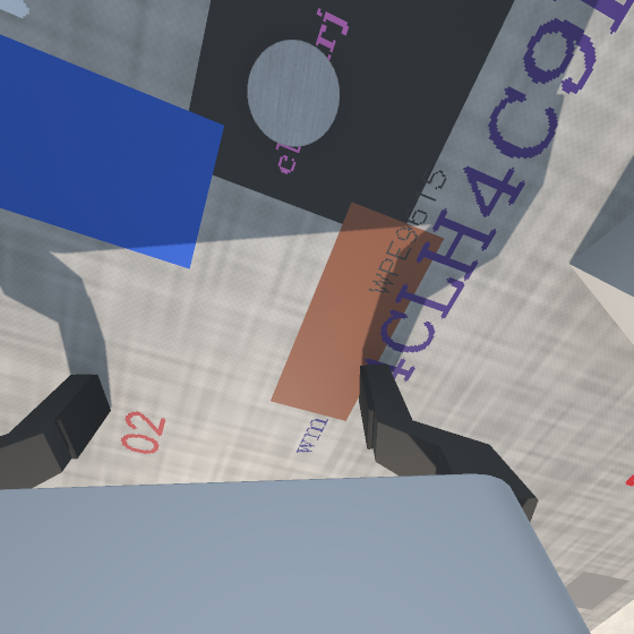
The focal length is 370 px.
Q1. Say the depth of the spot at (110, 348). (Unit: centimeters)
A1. 13 cm

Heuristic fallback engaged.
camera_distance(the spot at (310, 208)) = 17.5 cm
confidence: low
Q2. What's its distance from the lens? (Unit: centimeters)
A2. 11.1 cm

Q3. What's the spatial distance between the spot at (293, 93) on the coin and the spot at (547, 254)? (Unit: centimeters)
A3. 9.2 cm

